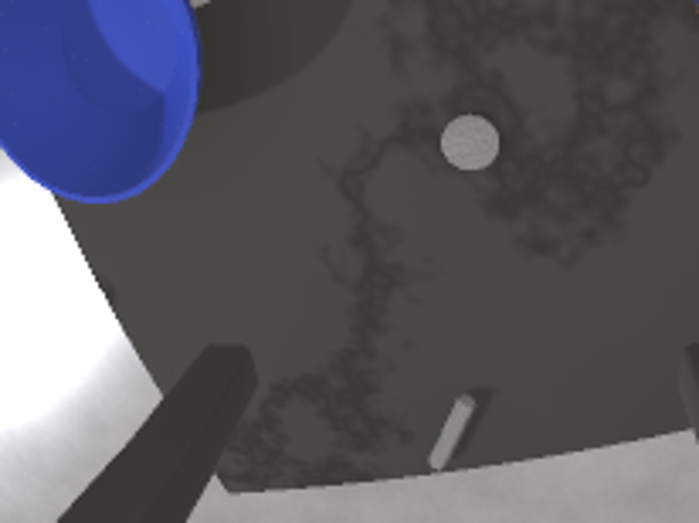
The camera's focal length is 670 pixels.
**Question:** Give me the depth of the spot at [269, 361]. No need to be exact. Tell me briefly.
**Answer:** Approximately 14 in.

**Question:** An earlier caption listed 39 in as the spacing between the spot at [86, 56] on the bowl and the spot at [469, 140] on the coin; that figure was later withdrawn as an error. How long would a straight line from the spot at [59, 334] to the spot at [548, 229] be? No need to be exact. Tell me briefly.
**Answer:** Around 12 in.

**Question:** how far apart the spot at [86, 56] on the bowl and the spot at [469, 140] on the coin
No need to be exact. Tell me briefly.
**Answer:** The distance is about 7 in.

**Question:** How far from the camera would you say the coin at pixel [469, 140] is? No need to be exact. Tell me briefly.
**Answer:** Roughly 10 in from the viewpoint.

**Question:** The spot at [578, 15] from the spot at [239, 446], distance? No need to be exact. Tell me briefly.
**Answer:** Around 12 in.

